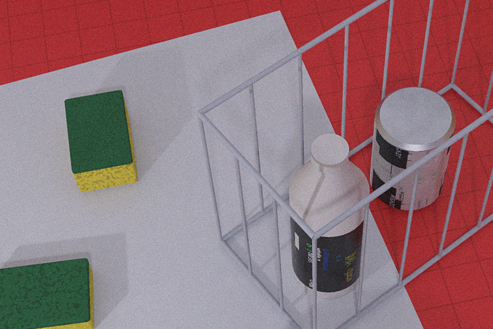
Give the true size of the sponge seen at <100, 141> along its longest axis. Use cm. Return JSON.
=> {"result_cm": 9.9}
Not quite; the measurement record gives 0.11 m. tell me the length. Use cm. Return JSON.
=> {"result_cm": 11}
